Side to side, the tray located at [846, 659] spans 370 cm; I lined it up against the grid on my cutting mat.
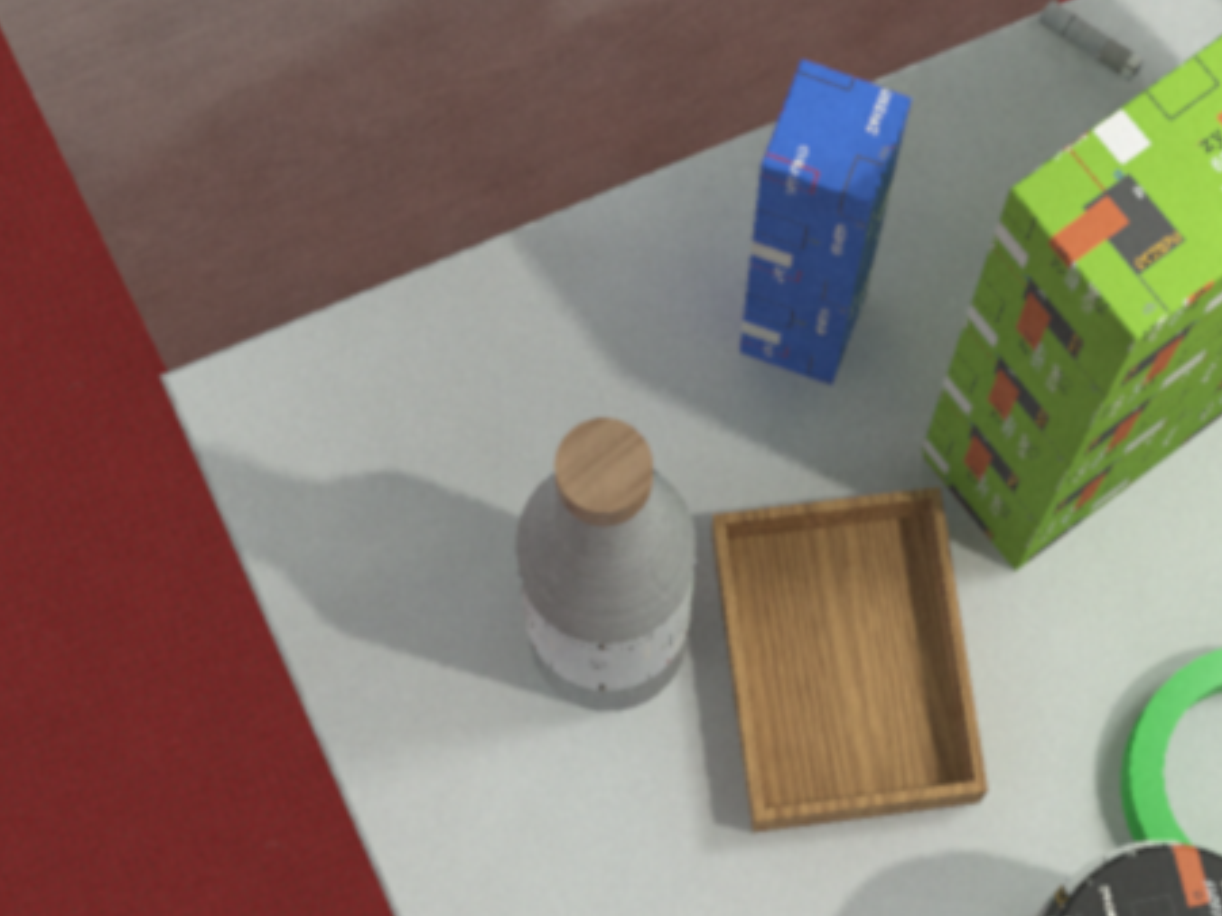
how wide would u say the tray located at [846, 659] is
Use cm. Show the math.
370 cm can't be right, so I'll go by the picture.
Distance: about 110.4 cm
Edges: (733, 674), (963, 642)
Size in pixels = sqrt((963 - 733)^2 + (674 - 642)^2) = 232 px
Focal length: about 2970 px
Physical size = distance * size in pixels / focal length = 110.4 * 232 / 2970 = 8.6 cm
